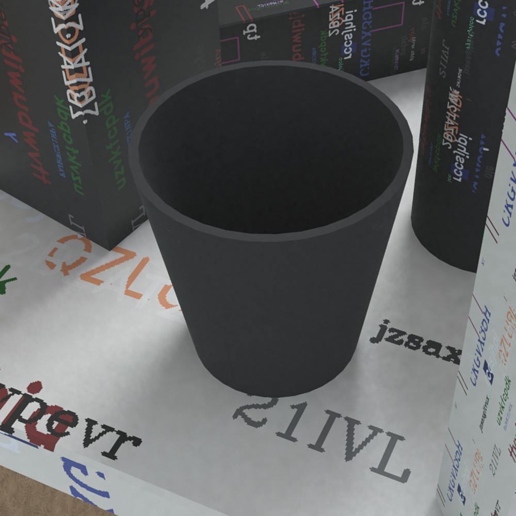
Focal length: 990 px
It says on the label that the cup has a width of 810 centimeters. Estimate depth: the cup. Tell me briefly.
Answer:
It's 35.4 centimeters away.
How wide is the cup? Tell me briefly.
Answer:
810 centimeters can't be right. It looks like about 7.9 centimeters.
